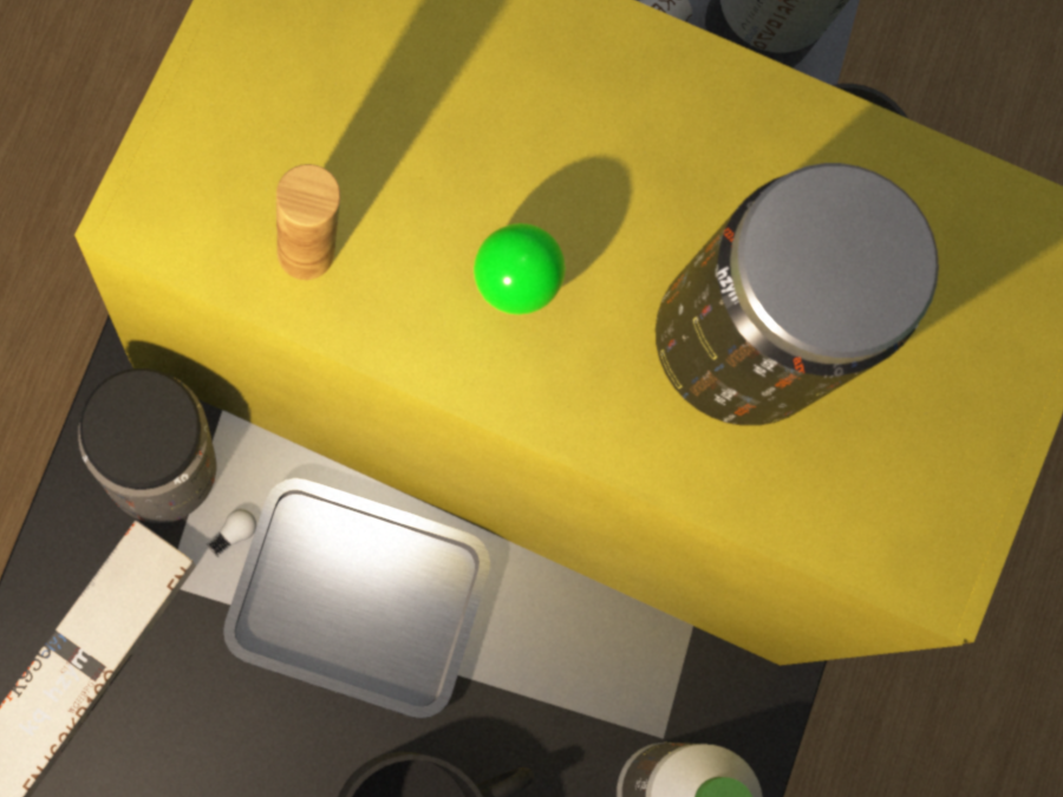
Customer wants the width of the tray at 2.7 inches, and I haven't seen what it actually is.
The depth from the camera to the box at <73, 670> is 39.3 inches.
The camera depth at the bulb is 40.8 inches.
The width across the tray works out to 5.8 inches.
